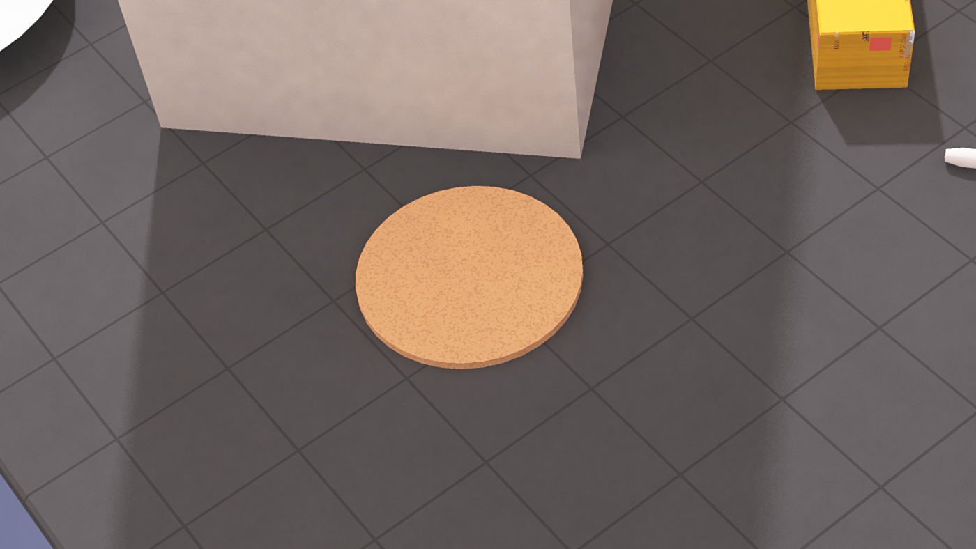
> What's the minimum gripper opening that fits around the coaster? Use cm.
About 9.7cm.
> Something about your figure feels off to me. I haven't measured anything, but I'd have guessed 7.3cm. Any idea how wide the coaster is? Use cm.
About 9.7cm.
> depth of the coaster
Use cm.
About 74.2cm.
